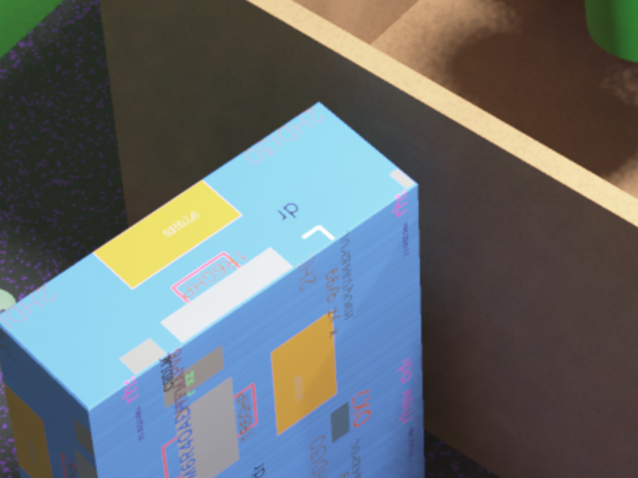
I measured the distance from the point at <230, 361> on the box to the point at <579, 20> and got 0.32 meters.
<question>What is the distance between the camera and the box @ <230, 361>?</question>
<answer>0.99 meters</answer>
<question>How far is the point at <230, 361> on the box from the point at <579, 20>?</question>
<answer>0.32 meters</answer>
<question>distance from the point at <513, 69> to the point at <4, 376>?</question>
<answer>0.32 meters</answer>
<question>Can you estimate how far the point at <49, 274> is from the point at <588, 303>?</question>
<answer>0.25 meters</answer>
